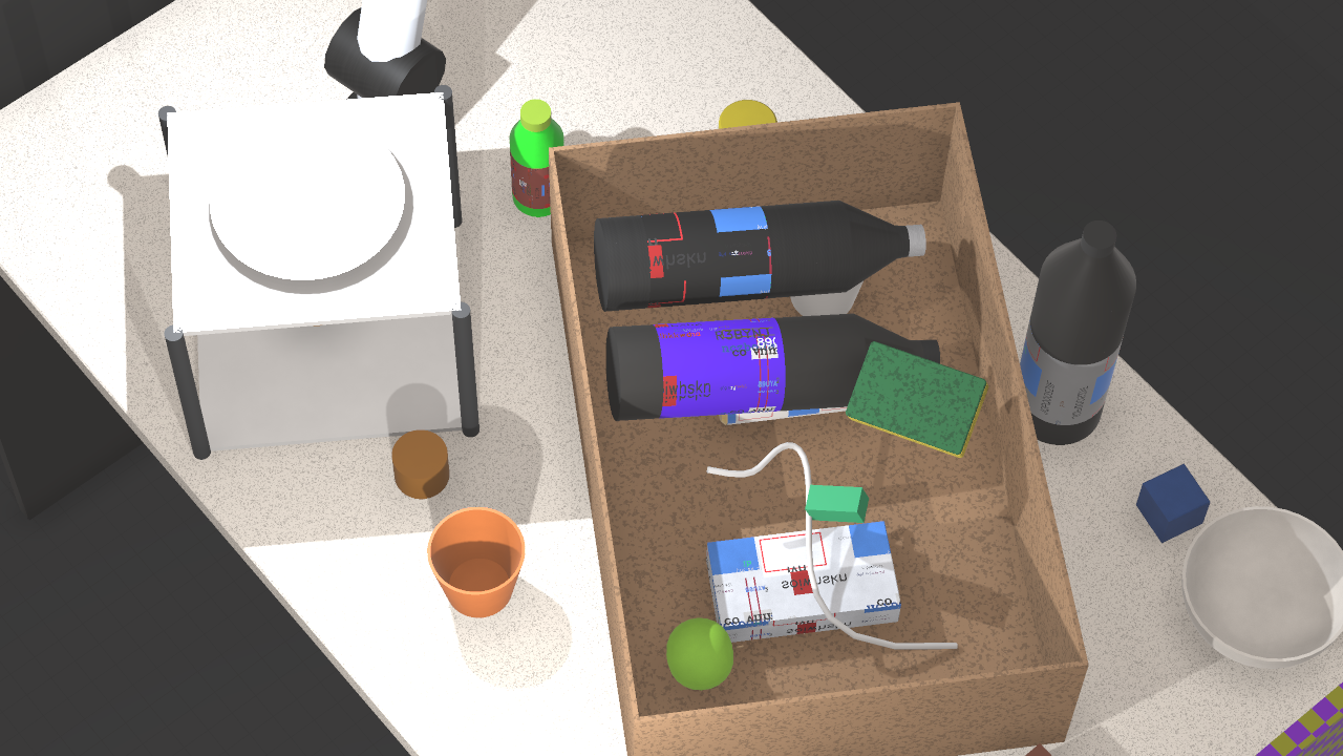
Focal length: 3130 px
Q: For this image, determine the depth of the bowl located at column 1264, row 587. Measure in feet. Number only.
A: 9.7
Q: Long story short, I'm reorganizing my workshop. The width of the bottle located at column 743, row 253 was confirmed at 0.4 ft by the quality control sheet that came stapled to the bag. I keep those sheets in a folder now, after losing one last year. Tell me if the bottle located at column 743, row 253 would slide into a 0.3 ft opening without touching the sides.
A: nope
